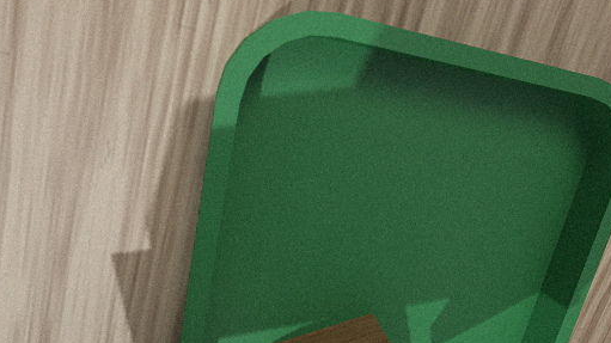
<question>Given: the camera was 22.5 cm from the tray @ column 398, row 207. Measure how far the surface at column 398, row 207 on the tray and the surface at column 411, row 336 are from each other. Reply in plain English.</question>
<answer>7.8 cm</answer>
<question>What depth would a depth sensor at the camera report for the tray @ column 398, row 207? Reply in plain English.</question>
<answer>The depth is 22.5 cm.</answer>
